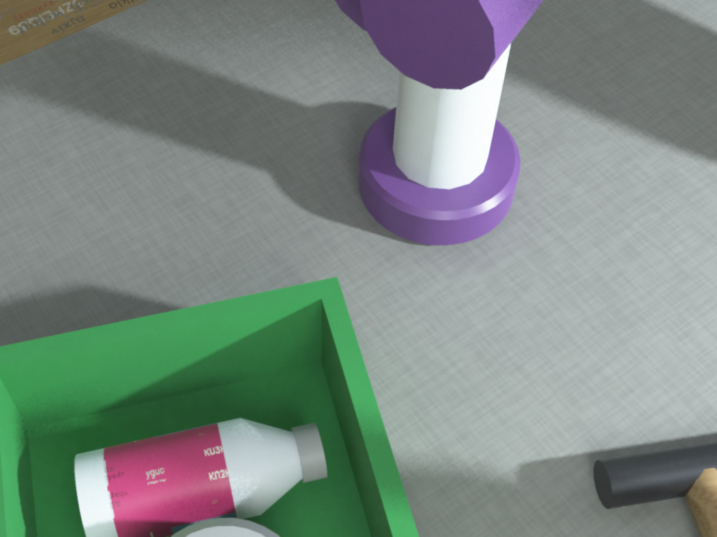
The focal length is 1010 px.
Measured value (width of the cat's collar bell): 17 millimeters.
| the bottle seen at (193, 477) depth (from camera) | 510 millimeters |
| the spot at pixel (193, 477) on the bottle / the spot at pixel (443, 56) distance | 255 millimeters |
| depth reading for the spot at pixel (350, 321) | 541 millimeters |
